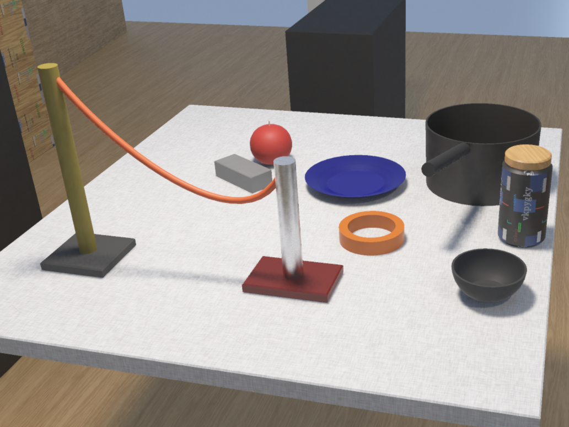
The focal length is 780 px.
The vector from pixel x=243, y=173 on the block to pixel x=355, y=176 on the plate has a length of 0.206 m.
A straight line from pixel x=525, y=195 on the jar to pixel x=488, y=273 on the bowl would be 0.134 m long.
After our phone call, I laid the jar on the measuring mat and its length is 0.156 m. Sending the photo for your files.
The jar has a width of 0.073 m.
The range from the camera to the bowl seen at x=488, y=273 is 1.123 m.
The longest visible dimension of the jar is 0.156 m.
